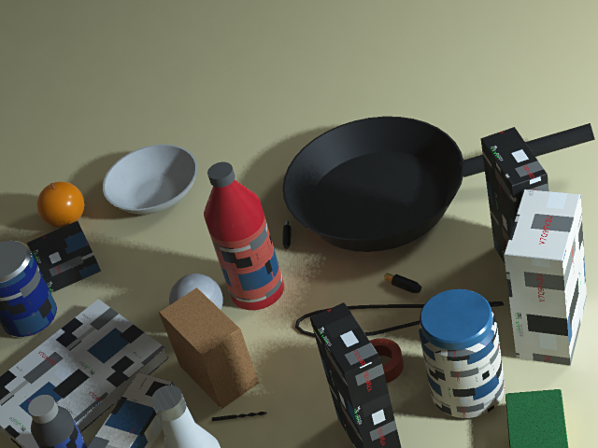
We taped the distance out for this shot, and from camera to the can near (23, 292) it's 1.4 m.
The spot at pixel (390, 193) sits 1.49 m from the camera.
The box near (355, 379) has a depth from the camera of 1.13 m.
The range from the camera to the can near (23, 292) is 1.4 m.
